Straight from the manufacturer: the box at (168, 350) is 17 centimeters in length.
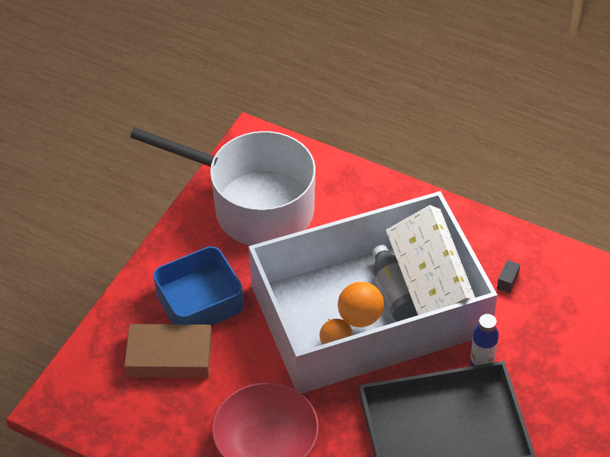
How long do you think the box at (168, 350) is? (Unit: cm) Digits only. 17
